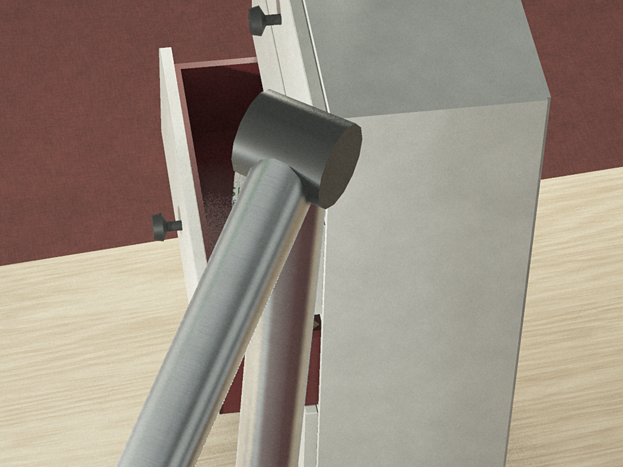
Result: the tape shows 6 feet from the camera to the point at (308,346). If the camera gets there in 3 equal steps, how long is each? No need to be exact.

2 feet.

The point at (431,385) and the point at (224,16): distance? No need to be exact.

6 feet.

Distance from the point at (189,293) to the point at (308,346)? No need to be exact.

1 foot.

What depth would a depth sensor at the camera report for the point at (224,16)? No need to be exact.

12 feet.

